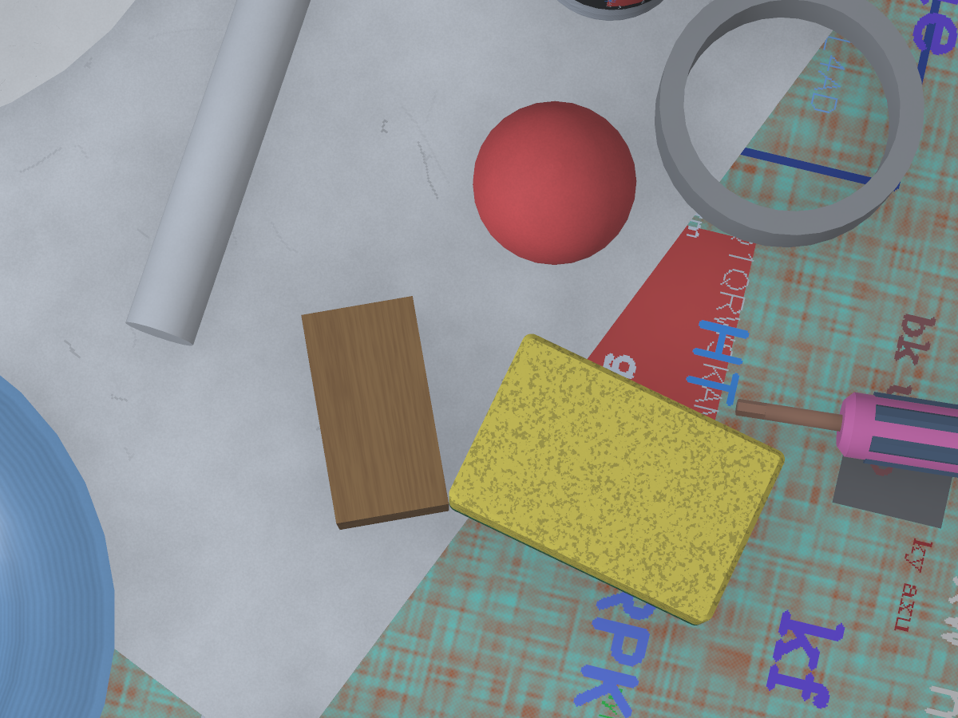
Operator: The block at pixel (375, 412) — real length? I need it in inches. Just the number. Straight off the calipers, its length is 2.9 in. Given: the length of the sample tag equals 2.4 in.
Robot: 2.9
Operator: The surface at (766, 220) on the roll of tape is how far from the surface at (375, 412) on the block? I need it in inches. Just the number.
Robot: 5.9
